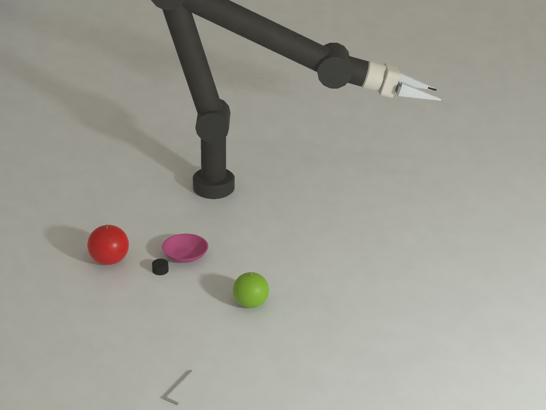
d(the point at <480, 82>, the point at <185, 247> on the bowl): 1.19 m.
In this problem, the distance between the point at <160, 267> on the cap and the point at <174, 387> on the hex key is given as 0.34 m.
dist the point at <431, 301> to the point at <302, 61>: 0.57 m.
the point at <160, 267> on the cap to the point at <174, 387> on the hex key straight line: 0.34 m.
